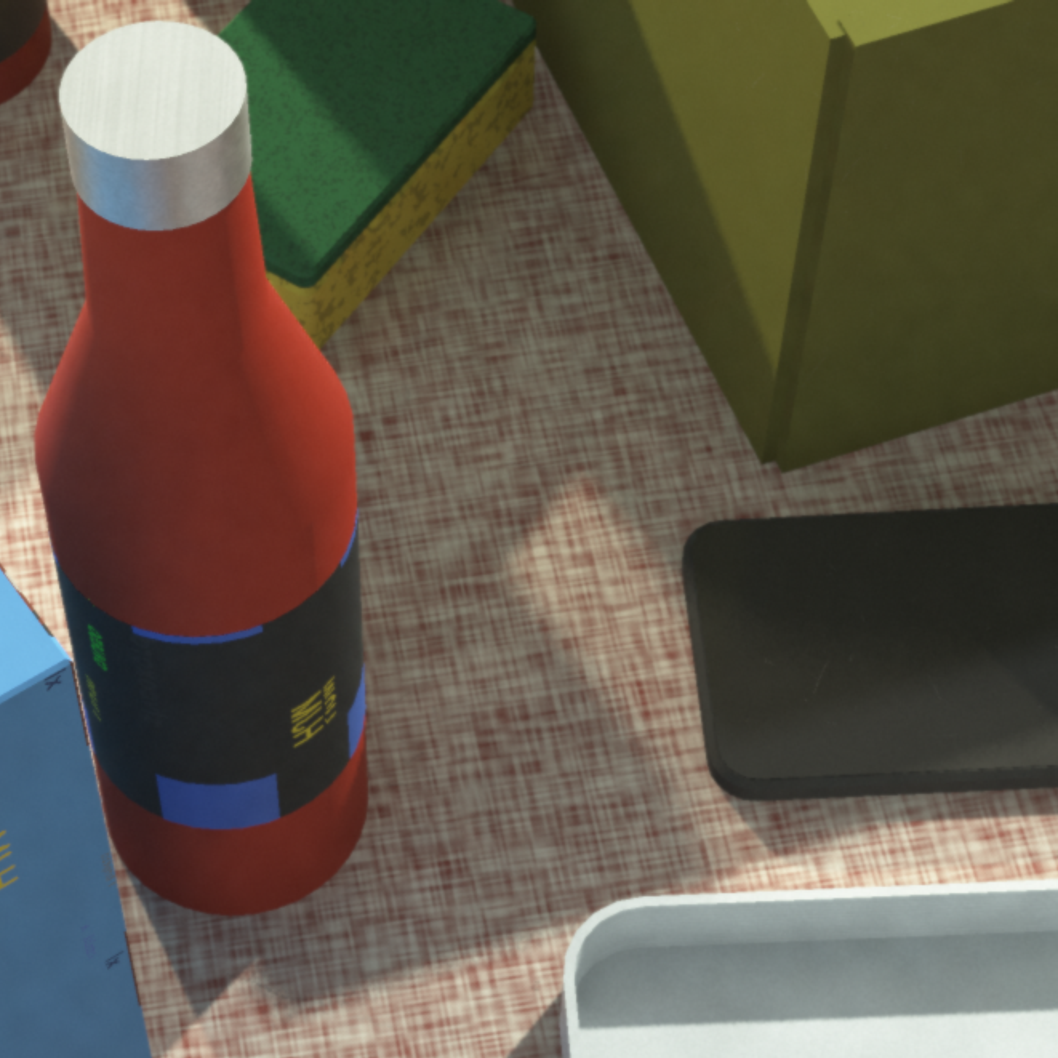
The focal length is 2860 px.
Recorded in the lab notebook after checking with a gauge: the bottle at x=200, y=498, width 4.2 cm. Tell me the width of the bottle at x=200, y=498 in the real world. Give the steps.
Physical size: about 4.2 cm (from the question)
No estimate is needed, so the answer is 4.2 cm.
